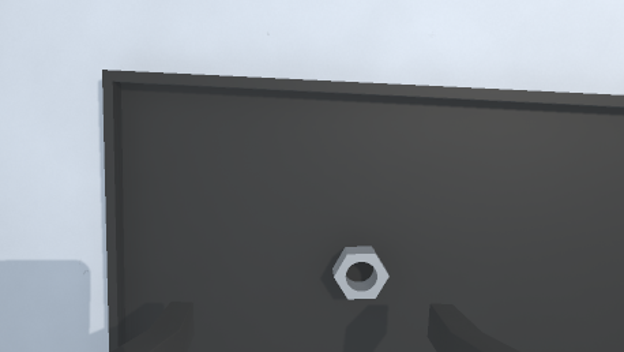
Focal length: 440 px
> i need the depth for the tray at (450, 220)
18.7 cm
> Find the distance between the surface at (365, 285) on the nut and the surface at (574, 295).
8.8 cm
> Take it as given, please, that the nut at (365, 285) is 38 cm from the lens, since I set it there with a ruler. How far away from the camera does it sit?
38 cm
